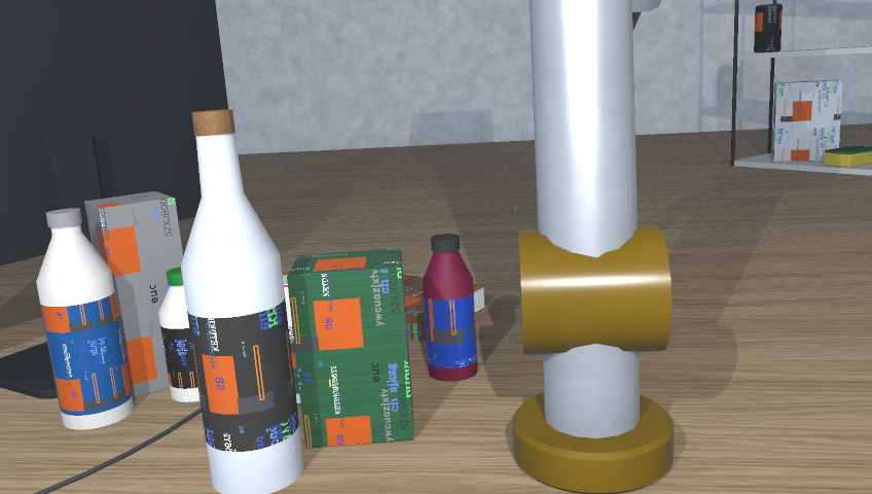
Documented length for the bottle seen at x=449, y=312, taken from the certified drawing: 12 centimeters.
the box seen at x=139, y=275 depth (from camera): 62.1 centimeters.
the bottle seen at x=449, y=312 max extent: 12 centimeters.
